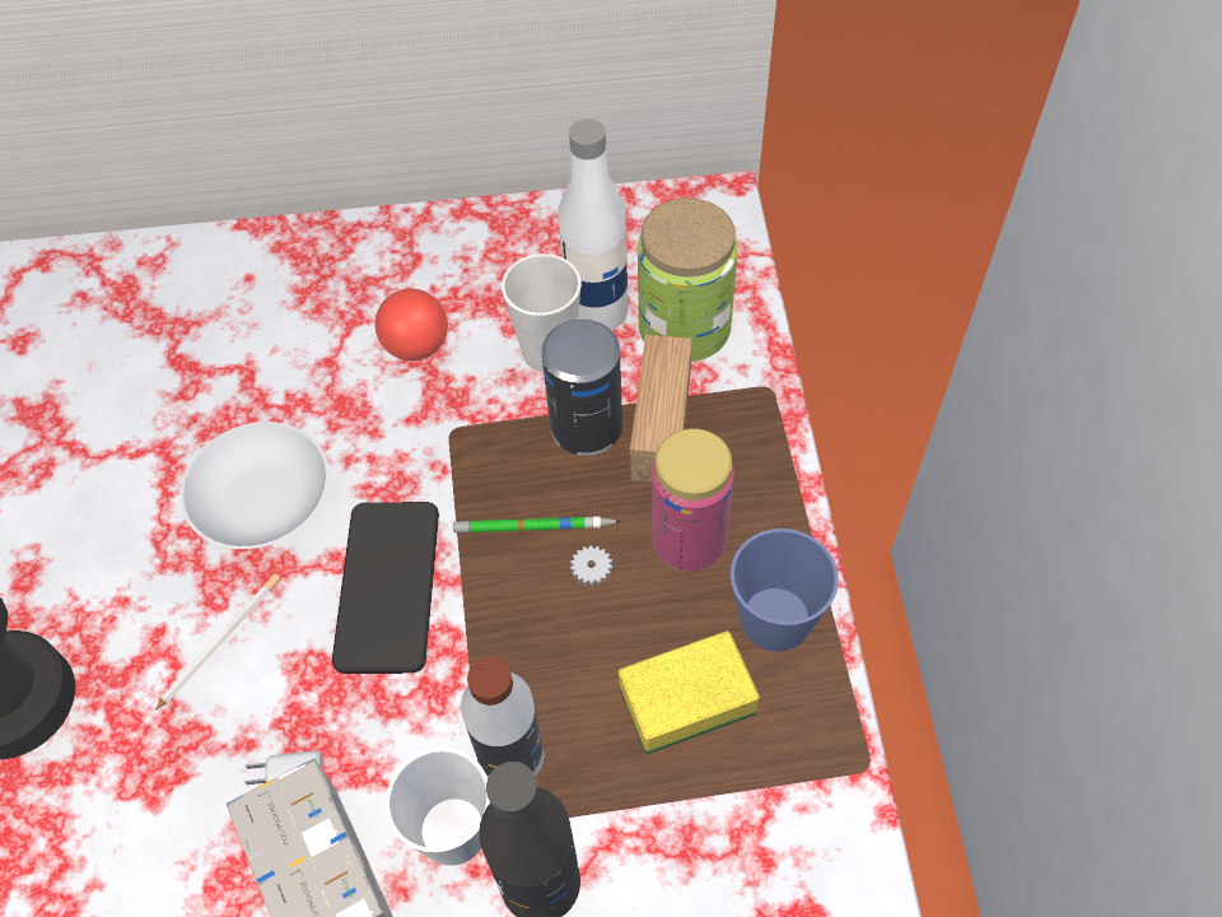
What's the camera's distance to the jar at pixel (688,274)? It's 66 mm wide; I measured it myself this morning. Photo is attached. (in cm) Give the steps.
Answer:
True size ≈ 6.6 cm (as stated)
Opposite edges: (638, 279), (735, 279)
Apparent size = 735 - 638 = 97 px
Focal length ≈ 1260 px
Distance from the camera = focal length × true size / apparent size = 1260 × 6.6 / 97 = 85.7 cm
